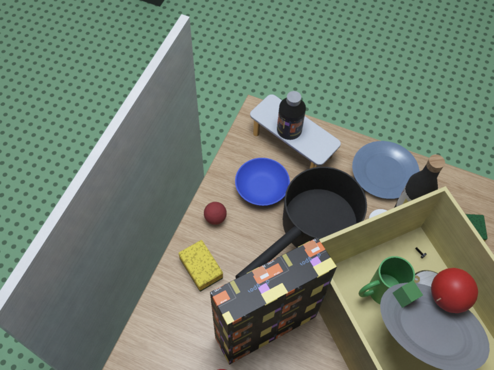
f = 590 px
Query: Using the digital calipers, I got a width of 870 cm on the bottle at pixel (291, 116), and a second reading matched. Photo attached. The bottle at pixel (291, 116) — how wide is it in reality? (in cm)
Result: 870 cm can't be right. It looks like about 5.5 cm.
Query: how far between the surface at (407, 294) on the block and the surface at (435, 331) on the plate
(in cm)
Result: 8.1 cm
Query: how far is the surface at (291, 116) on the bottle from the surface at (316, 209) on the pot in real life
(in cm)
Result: 21.8 cm
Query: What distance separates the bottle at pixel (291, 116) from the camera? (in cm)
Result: 123.6 cm
